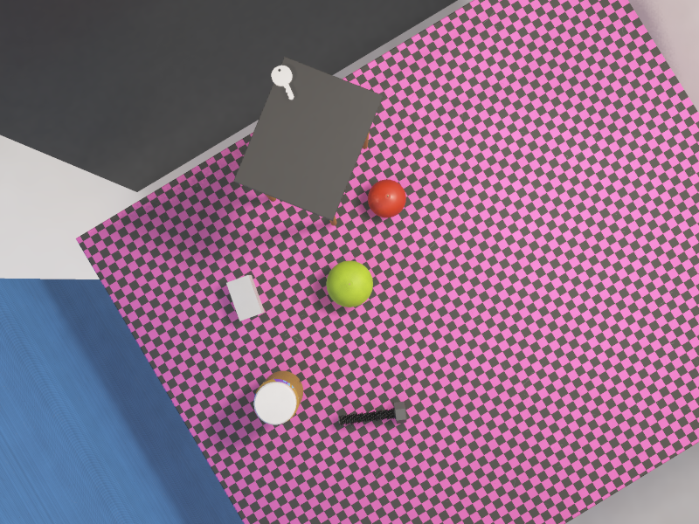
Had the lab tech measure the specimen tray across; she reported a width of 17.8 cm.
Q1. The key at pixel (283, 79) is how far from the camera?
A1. 86.5 cm.

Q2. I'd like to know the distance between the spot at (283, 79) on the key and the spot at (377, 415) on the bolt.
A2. 56.5 cm.

